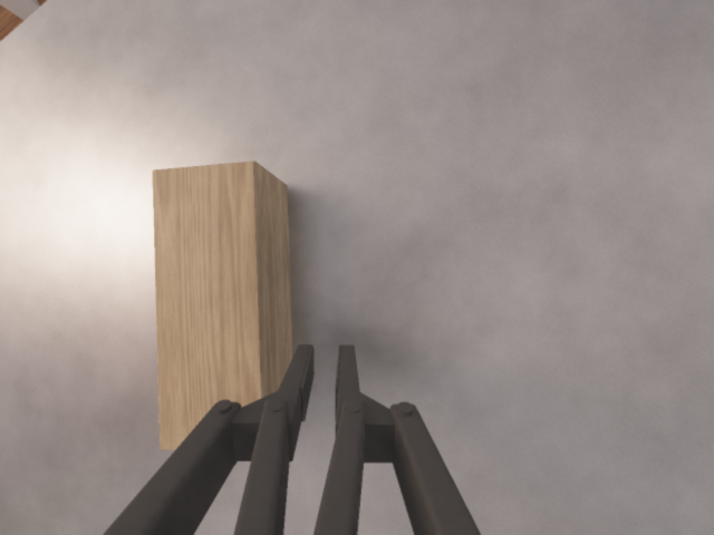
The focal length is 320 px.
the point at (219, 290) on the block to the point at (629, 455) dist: 19.1 cm
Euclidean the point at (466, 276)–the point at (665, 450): 11.3 cm
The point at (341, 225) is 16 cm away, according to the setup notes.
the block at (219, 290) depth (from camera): 12.8 cm
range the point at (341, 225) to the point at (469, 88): 8.8 cm
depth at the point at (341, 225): 16 cm
